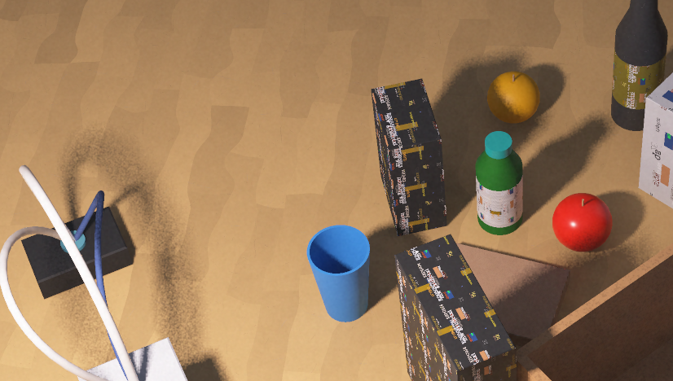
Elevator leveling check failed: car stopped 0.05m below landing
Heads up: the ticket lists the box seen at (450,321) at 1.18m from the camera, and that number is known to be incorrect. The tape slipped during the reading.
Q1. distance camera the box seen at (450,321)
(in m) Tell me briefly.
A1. About 1.54m.

